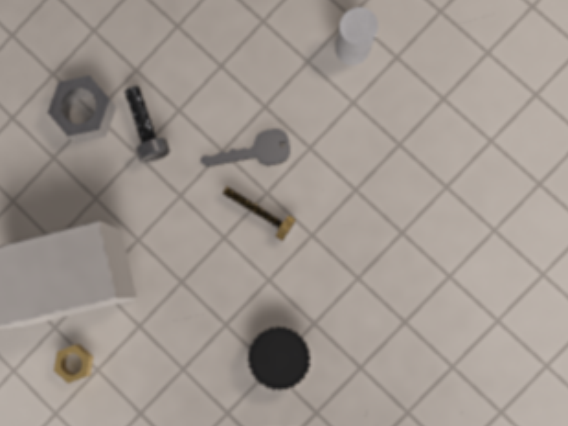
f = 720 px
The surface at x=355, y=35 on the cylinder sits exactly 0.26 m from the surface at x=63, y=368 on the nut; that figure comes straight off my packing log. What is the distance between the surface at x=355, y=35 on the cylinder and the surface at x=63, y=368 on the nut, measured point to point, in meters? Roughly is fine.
0.26 m.

